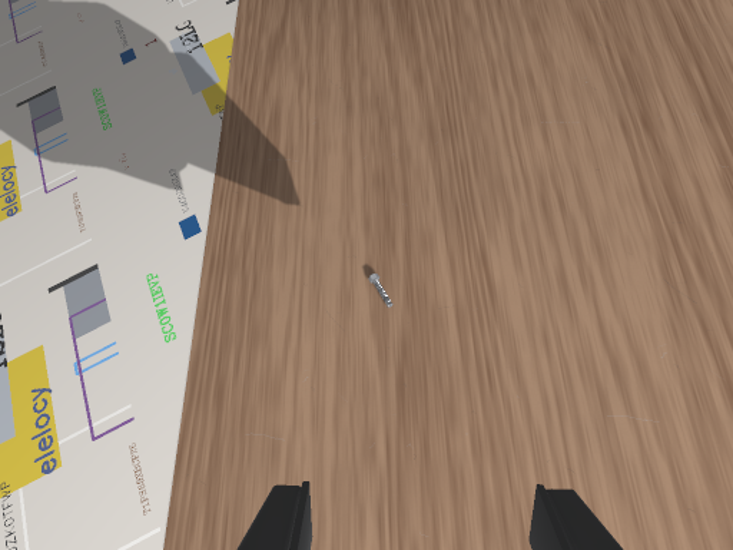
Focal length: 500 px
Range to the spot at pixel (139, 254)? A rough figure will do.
11in
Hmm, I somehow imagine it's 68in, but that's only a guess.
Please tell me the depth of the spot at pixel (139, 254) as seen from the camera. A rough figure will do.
11in
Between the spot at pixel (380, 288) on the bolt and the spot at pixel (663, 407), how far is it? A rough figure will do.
5in
